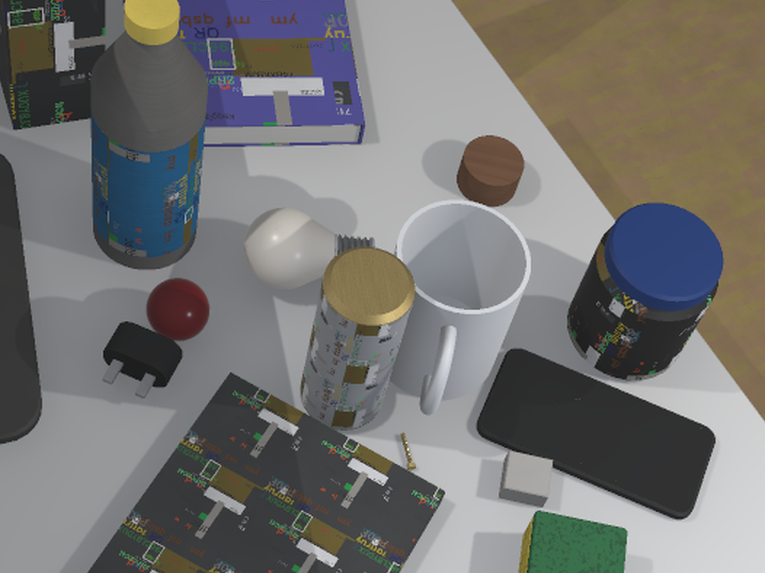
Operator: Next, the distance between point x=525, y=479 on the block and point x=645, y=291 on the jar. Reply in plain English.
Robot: Around 13.7 centimetres.
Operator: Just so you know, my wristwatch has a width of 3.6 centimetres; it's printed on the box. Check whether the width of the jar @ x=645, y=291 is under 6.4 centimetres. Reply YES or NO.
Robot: NO
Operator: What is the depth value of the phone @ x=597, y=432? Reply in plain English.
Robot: Around 103.4 centimetres.
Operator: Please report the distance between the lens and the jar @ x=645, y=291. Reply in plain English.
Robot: About 97.9 centimetres.
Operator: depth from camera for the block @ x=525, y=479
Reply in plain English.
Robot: Roughly 99.9 centimetres.
